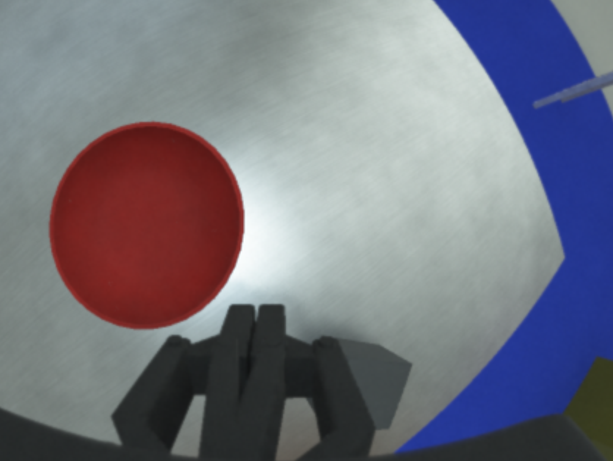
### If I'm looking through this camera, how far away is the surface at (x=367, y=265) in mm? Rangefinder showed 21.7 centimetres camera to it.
217

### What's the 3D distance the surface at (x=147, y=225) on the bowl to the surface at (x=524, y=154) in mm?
363

